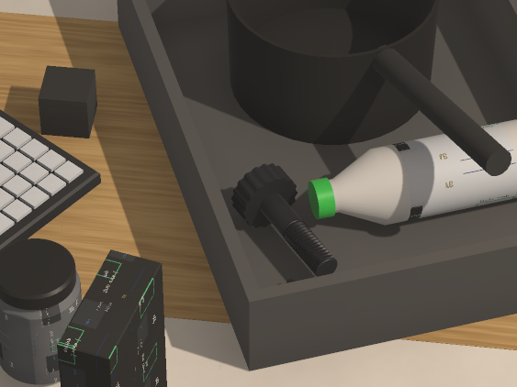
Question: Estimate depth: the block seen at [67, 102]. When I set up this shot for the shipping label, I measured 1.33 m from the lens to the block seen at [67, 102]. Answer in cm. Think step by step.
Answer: Depth = 133.0 cm (as stated)
No estimate is needed, so the answer is 133.0 cm.
